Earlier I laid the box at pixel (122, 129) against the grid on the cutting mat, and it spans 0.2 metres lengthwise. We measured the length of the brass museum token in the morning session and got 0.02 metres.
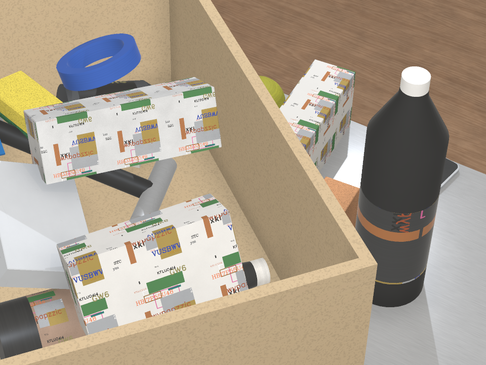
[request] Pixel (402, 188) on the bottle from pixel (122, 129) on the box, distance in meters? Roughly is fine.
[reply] 0.3 metres
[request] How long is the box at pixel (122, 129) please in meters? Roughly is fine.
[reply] 0.2 metres
